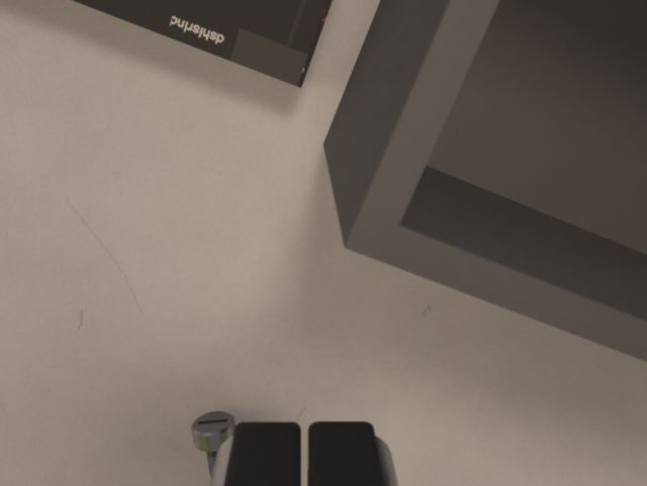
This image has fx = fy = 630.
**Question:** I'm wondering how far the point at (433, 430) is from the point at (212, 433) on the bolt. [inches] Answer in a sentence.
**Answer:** In the real scene, the point at (212, 433) on the bolt and the point at (433, 430) are separated by 2.4 in, point to point.

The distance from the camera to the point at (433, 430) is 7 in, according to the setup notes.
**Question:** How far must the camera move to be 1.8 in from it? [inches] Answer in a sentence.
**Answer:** It works out to 5.2 in.

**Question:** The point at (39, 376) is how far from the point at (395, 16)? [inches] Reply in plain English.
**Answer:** Straight-line distance, the point at (395, 16) to the point at (39, 376): 5.2 in.

